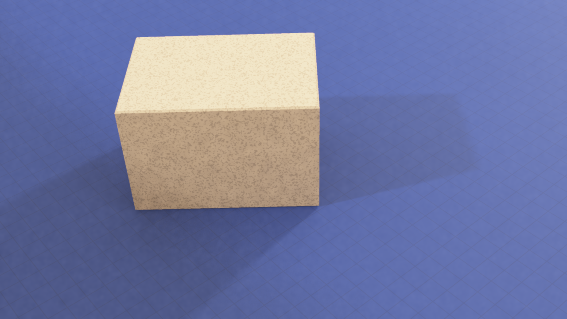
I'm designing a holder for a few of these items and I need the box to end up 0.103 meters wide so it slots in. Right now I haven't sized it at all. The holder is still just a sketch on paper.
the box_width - 0.084 meters
